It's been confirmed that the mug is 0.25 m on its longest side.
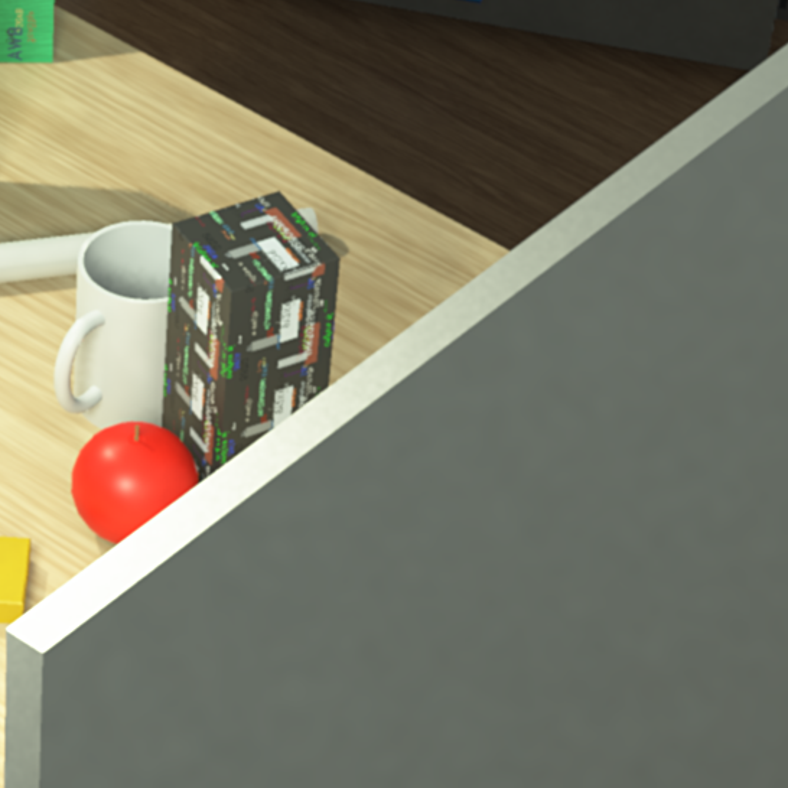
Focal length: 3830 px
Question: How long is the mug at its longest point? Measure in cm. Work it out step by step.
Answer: Physical span ≈ 25.0 cm, as given
There's nothing to calculate: the length is 25.0 cm.
